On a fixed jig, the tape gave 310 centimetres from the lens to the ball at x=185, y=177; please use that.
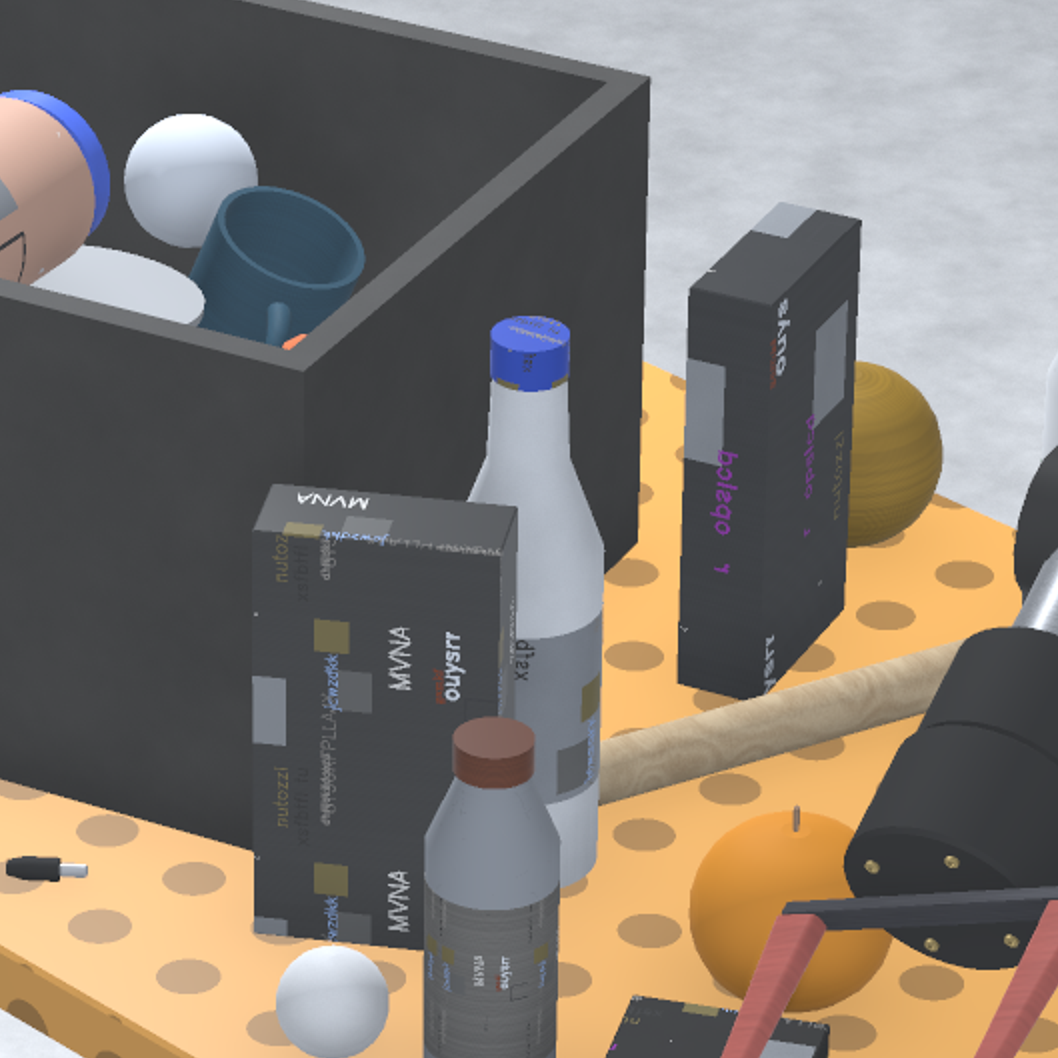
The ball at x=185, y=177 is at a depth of 310 centimetres.
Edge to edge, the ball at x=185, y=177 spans 6 centimetres.
